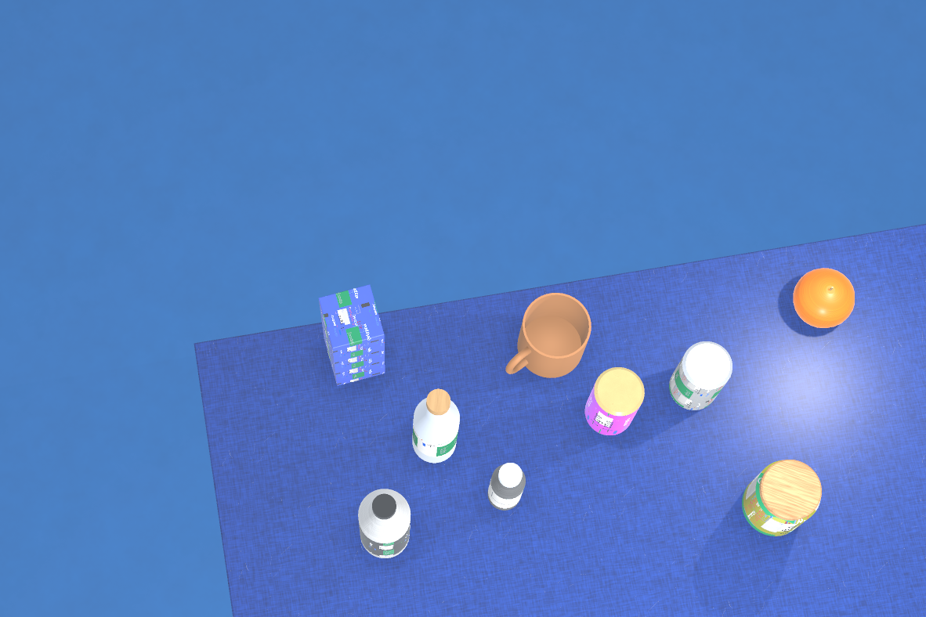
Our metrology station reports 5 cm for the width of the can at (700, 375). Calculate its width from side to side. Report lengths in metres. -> 0.05
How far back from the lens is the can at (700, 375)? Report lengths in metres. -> 1.78
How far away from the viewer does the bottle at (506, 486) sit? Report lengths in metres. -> 1.75
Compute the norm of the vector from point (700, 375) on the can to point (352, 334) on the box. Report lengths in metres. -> 0.36
